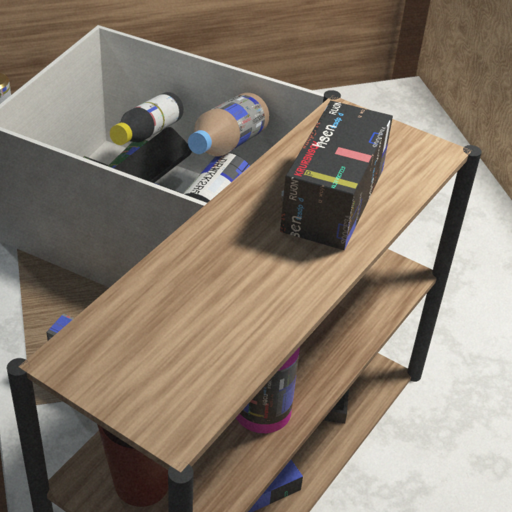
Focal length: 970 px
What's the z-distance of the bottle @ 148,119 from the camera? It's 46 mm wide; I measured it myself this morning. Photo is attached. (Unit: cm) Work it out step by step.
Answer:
Real size ~ 4.6 cm (your figure)
Opposite edges: (139, 106), (153, 134)
Size in the image = sqrt((153 - 139)**2 + (134 - 106)**2) = 31 px
Depth = focal length * real size / size in the image = 970 * 4.6 / 31 = 143.9 cm
